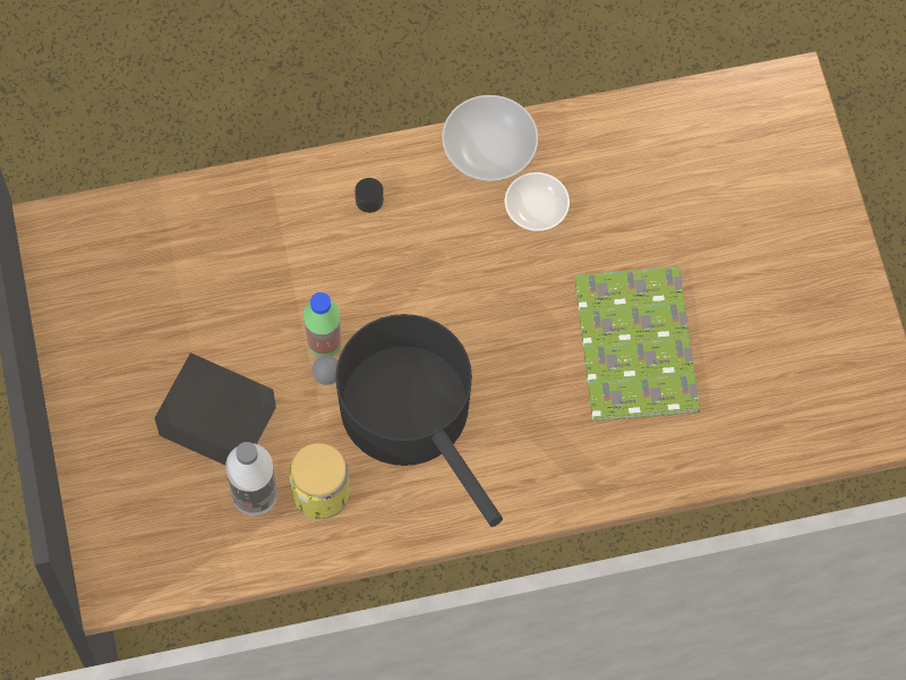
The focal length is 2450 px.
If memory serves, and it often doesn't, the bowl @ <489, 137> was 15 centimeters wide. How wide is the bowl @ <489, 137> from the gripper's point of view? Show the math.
Depth ≈ 384.3 cm
Edges: (442, 138), (537, 138)
Size in the image = 537 - 442 = 95 px
True size = depth * size in the image / focal length = 384.3 * 95 / 2450 = 14.9 cm
